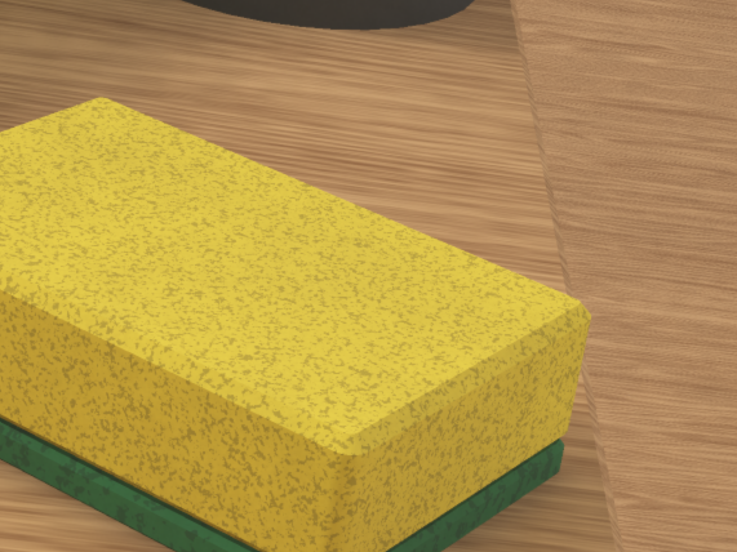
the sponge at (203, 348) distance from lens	34 centimeters
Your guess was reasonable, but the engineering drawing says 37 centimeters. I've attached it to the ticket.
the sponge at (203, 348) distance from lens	37 centimeters
